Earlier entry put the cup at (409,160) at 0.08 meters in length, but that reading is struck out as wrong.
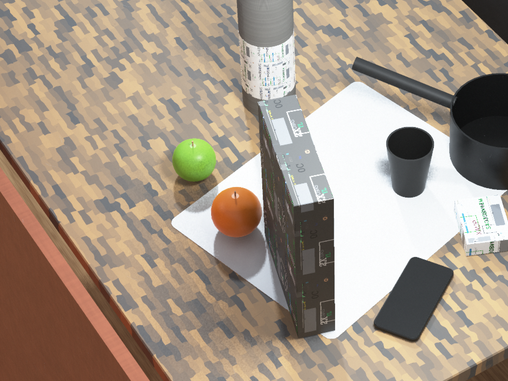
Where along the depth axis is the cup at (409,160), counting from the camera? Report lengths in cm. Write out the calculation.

Real size ≈ 10.9 cm
Edge pixels: (407, 126), (417, 195)
Size in pixels = sqrt((417 - 407)^2 + (195 - 126)^2) = 70 px
Focal length ≈ 1760 px
Distance from the camera = focal length * real size / size in pixels = 1760 * 10.9 / 70 = 274.1 cm
